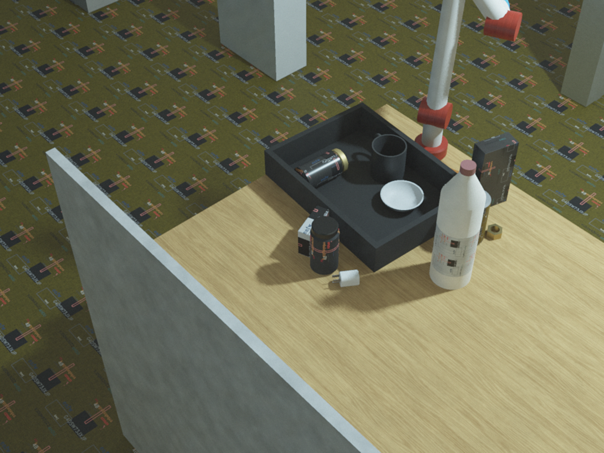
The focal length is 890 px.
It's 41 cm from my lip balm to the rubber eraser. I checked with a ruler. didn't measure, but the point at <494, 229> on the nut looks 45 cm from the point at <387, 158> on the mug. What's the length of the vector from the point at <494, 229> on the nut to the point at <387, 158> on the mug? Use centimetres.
About 29 cm apart.

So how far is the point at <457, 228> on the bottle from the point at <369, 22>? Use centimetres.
216 cm or so.

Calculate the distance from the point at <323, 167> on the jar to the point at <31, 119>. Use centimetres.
About 164 cm, straight-line.

